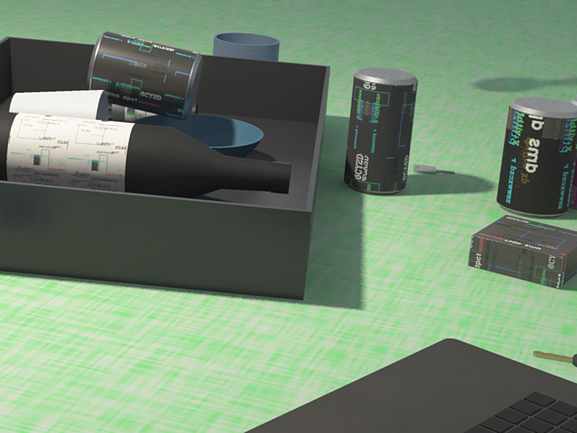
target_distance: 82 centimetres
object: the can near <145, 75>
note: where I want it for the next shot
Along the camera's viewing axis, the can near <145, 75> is 137 centimetres out.
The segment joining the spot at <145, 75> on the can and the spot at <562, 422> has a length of 67 centimetres.
